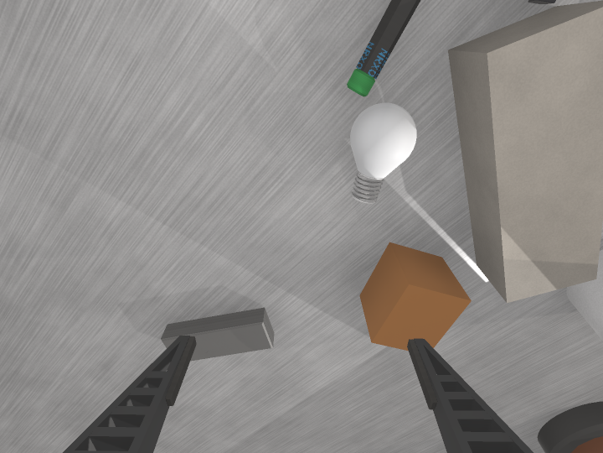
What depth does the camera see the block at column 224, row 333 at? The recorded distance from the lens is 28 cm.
28 cm

